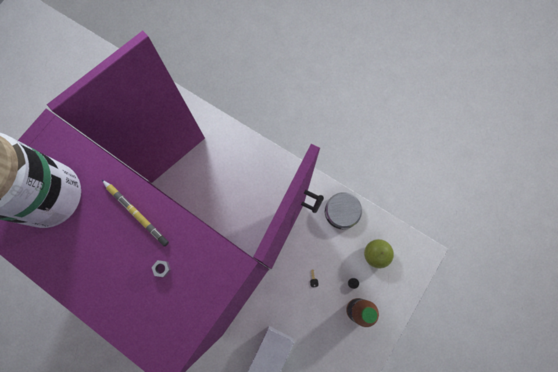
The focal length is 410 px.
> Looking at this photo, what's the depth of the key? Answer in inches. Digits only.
37.8
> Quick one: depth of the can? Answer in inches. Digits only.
37.9
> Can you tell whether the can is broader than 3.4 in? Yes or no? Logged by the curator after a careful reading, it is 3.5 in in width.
Yes.
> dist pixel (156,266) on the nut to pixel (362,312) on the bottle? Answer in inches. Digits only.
19.1
